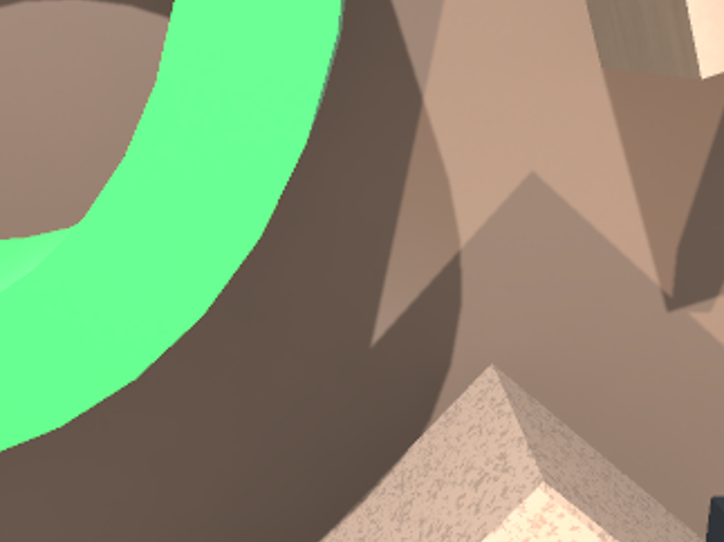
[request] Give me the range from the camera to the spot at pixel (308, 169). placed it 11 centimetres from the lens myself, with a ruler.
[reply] 11 centimetres.
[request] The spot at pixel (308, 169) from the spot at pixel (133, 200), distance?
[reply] 4.4 centimetres.
